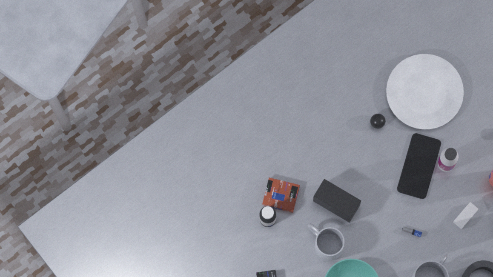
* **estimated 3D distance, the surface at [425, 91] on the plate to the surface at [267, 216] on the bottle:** 54 cm
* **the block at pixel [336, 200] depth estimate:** 488 cm
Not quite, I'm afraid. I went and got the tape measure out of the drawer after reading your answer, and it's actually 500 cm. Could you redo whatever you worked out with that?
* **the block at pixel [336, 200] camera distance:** 500 cm
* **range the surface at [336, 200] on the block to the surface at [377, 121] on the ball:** 25 cm
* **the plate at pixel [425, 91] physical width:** 20 cm
